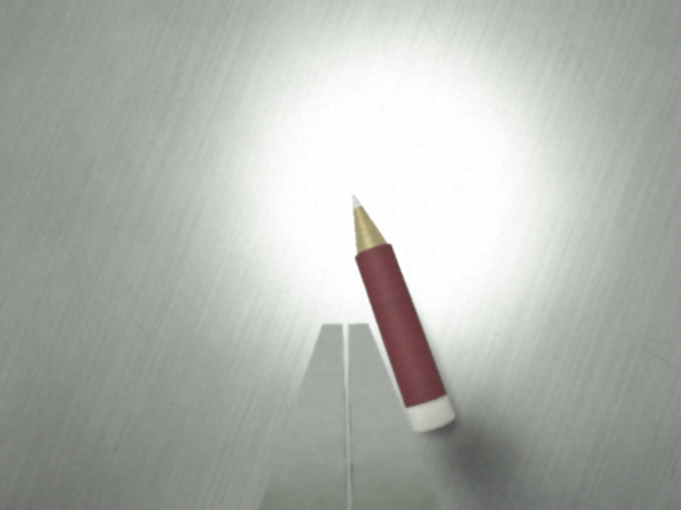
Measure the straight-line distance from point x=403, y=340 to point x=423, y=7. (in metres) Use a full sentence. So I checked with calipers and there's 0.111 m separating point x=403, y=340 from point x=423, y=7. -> Taking depth into account, point x=403, y=340 and point x=423, y=7 are 0.111 m apart.
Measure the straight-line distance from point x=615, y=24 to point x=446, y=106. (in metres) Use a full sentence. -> The distance from point x=615, y=24 to point x=446, y=106 is 0.055 m.
